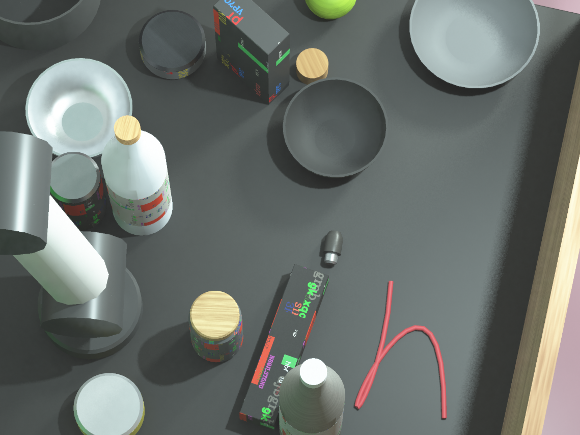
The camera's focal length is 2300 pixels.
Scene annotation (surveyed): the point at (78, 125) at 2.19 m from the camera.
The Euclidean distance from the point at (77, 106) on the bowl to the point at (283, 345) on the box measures 0.31 m.
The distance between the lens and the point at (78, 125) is 2.19 m.
